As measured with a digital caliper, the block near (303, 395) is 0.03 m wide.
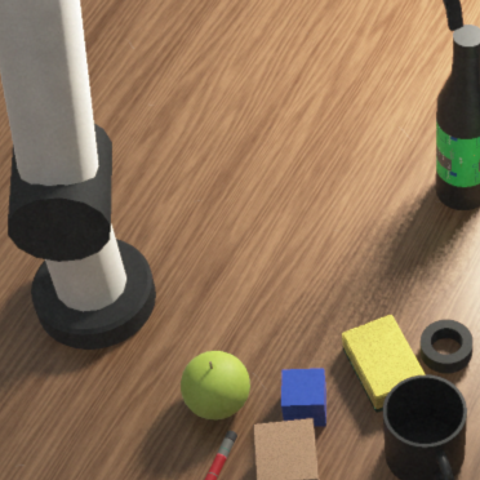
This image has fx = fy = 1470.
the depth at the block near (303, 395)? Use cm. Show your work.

Real size ≈ 3.0 cm (given)
Edge pixels: (281, 397), (325, 397)
Size in the image = 325 − 281 = 44 px
Depth = focal length × real size ÷ size in the image = 1470 × 3.0 ÷ 44 = 100.2 cm
